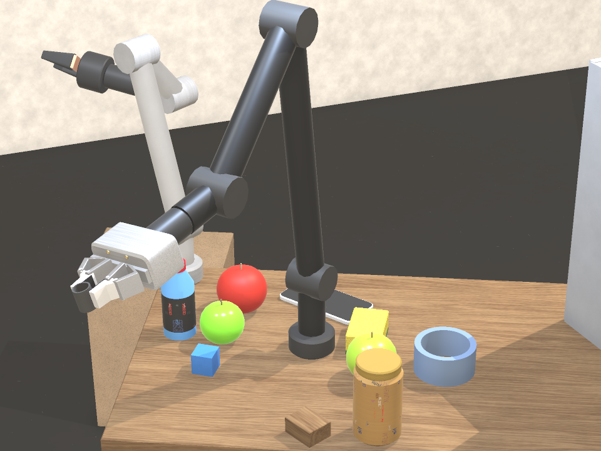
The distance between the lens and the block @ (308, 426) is 6.4 ft.
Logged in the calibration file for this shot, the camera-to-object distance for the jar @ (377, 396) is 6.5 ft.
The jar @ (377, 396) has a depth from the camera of 6.5 ft.
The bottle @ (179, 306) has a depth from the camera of 7.4 ft.
